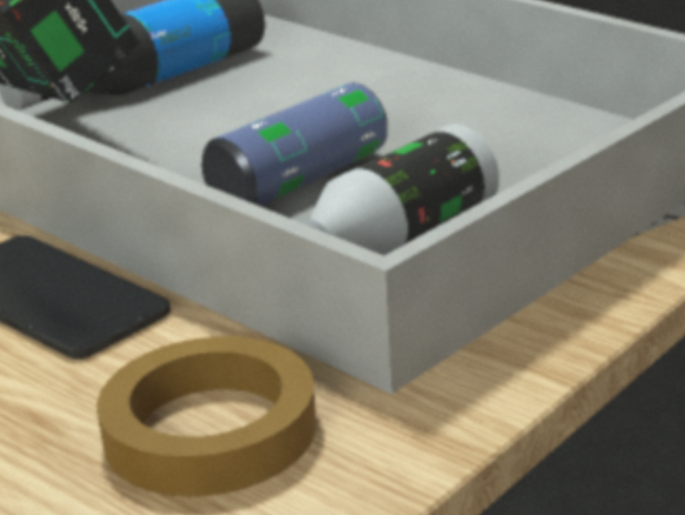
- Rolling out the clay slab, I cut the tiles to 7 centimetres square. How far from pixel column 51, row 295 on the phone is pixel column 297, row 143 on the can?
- 19.4 centimetres.
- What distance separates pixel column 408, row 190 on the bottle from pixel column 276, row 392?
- 17.2 centimetres.
